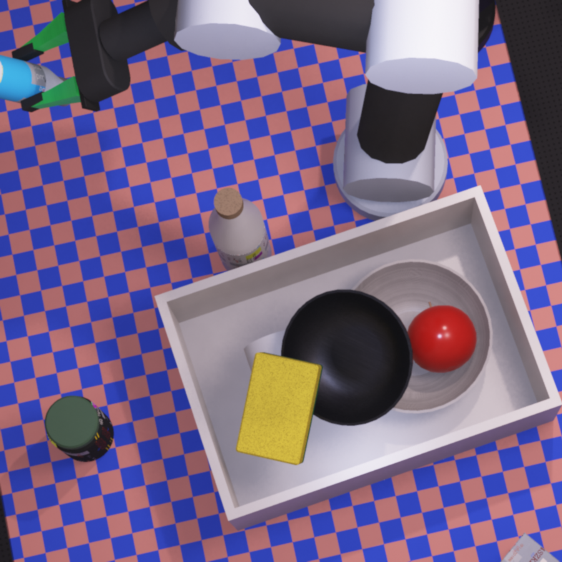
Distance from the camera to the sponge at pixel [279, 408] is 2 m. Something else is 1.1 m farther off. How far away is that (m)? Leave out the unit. 3.1
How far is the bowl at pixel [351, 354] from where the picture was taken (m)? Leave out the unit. 2.05
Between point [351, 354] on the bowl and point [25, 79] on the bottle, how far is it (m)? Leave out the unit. 0.47
